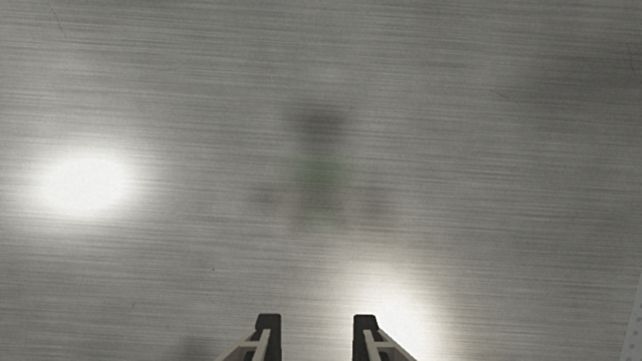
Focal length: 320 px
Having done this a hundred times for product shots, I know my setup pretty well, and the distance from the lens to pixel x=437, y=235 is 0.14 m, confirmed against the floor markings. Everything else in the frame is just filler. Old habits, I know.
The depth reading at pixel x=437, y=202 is 0.14 m.
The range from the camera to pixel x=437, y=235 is 0.14 m.
